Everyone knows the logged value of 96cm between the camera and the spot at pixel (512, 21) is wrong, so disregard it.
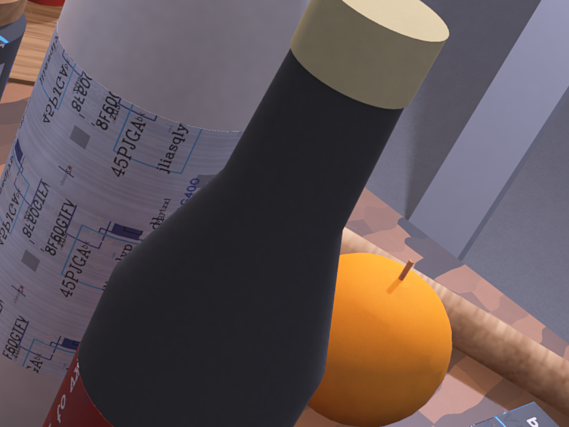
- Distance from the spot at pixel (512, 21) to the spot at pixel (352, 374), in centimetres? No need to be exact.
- 321cm
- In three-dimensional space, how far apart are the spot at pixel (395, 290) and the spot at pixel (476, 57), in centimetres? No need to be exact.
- 268cm
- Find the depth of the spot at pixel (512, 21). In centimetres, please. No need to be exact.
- 352cm
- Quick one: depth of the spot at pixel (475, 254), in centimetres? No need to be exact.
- 211cm
